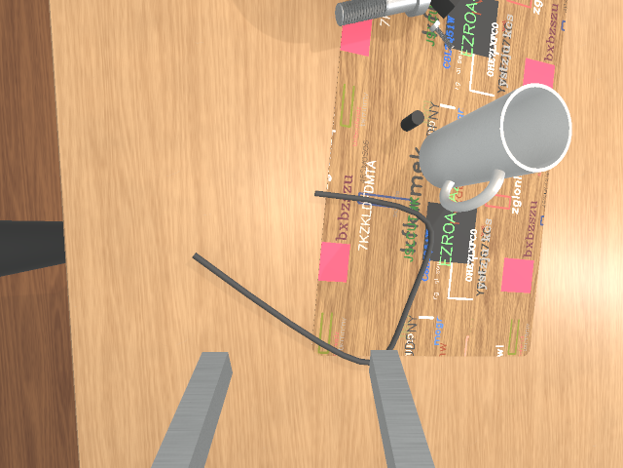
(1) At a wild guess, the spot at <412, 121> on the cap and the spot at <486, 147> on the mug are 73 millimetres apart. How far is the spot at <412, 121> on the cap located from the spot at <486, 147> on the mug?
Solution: 91 millimetres
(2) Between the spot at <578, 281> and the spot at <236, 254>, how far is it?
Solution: 458 millimetres
